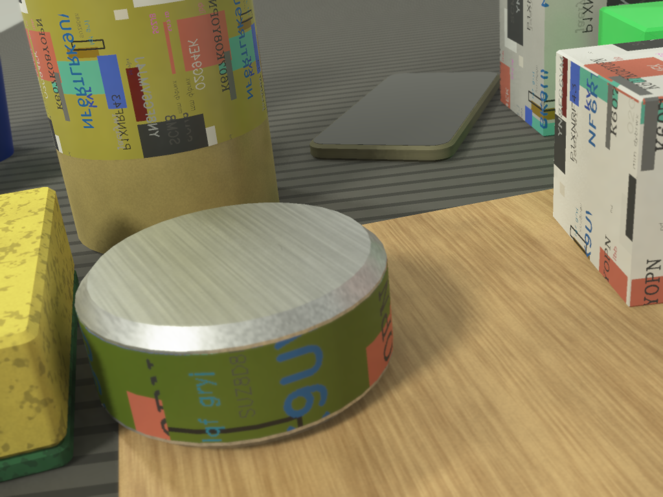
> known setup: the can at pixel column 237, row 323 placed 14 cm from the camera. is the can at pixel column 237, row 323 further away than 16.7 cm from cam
no
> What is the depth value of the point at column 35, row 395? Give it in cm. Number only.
14.3
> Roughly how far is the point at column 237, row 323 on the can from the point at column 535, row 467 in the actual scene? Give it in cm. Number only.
5.8
